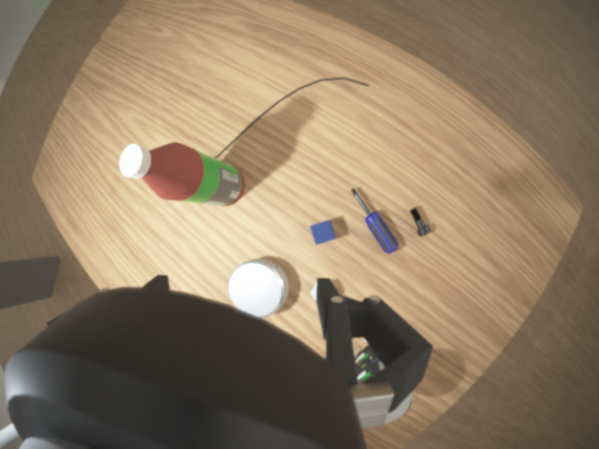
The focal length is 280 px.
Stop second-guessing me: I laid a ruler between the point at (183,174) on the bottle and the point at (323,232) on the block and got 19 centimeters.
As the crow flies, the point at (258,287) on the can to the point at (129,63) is 56 centimeters.
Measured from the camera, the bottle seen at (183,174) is 26 centimeters away.
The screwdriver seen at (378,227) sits 35 centimeters from the camera.
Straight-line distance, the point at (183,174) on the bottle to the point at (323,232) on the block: 19 centimeters.
